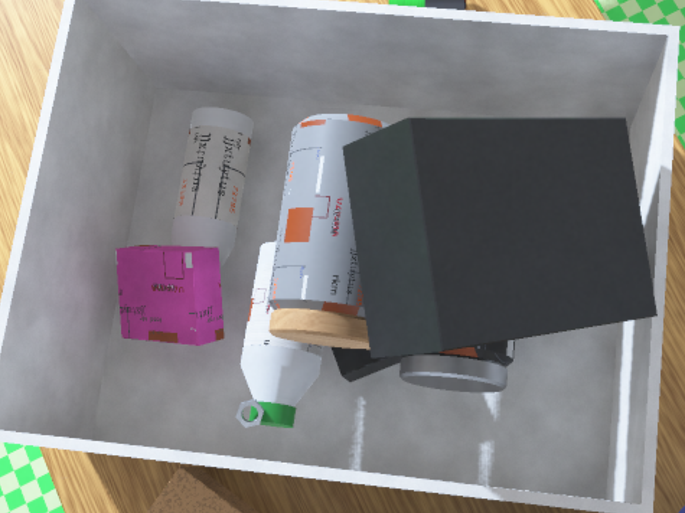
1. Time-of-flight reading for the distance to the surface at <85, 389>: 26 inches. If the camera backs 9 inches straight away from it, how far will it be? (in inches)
35 inches
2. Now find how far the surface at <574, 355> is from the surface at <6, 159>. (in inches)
16.6 inches
